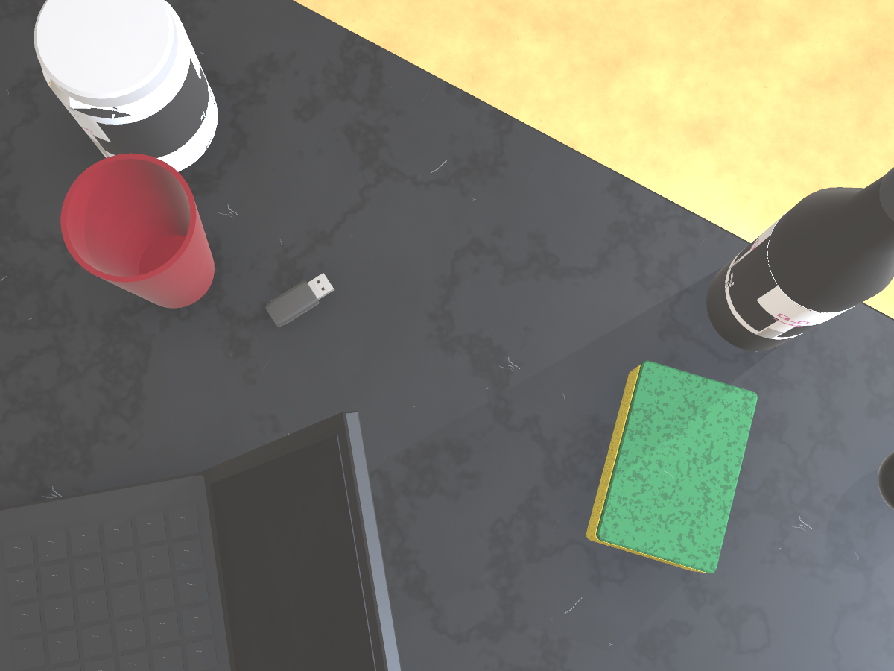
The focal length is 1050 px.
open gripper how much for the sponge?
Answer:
74 mm
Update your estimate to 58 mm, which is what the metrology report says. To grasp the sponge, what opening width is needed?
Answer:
58 mm
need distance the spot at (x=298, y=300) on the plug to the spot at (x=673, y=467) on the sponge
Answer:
191 mm
